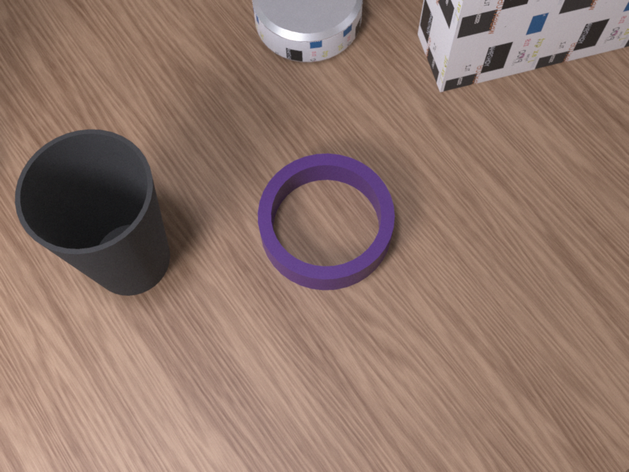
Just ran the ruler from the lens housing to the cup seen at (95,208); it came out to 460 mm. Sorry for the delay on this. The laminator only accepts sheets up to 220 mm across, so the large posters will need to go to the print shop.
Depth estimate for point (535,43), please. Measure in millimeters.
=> 499 mm
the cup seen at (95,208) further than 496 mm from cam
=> No
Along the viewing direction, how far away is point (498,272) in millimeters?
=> 476 mm
